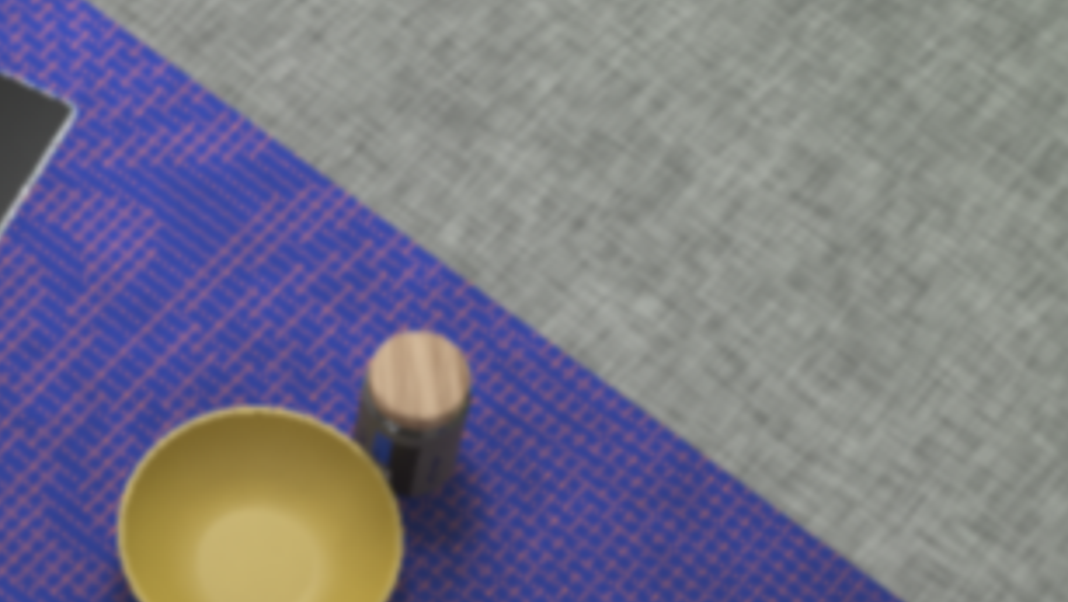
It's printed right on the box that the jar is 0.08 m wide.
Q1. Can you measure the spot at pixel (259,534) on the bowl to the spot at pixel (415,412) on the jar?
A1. 0.17 m

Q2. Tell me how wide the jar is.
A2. 0.08 m

